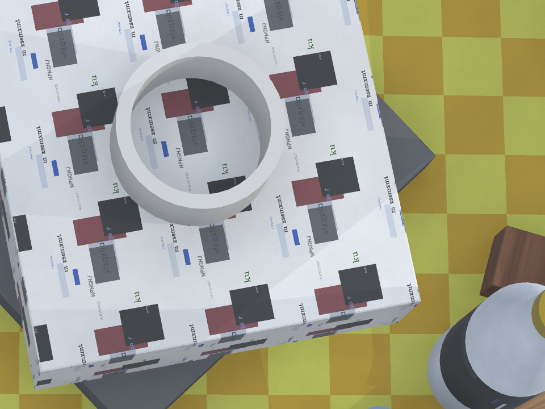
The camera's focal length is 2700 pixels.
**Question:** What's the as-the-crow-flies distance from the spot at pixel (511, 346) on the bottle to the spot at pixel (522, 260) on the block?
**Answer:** 0.15 m

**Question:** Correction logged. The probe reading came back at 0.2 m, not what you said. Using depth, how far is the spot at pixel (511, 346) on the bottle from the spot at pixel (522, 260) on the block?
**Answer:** 0.2 m

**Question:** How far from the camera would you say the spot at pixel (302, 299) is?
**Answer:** 1.93 m

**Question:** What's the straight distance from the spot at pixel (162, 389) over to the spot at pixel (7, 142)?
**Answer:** 0.23 m

